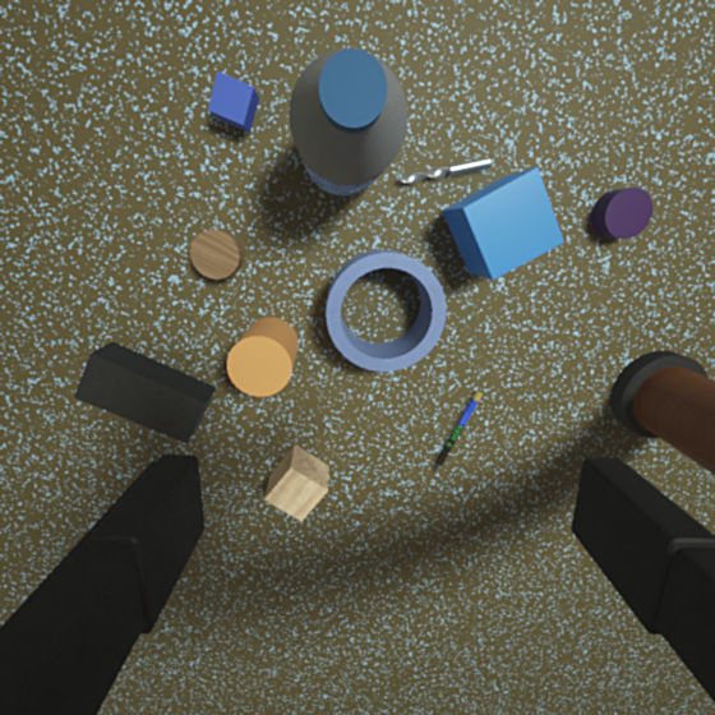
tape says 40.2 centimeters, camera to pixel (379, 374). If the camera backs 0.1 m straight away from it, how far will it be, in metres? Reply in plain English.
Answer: That would be 0.502 m.
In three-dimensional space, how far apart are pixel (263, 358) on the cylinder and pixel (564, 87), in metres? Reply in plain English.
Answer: I get 0.328 m.
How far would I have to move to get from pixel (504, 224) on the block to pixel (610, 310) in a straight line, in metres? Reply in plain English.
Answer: I get 0.17 m.
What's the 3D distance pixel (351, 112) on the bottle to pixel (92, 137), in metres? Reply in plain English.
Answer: I get 0.262 m.
